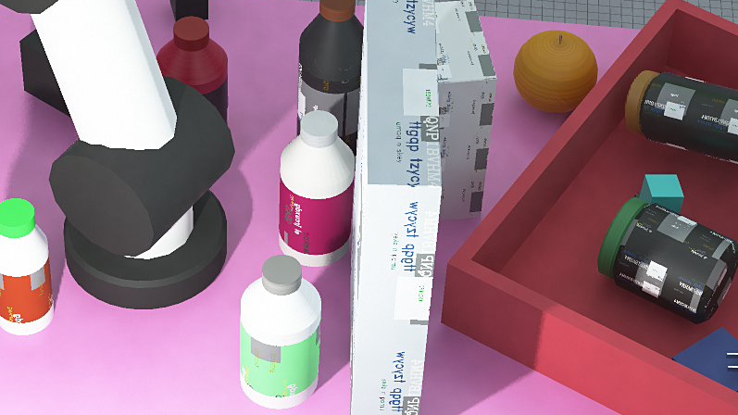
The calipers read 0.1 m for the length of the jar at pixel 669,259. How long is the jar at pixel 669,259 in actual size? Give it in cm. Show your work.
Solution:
Physical span: about 10.0 cm (given)
So the length is 10.0 cm.
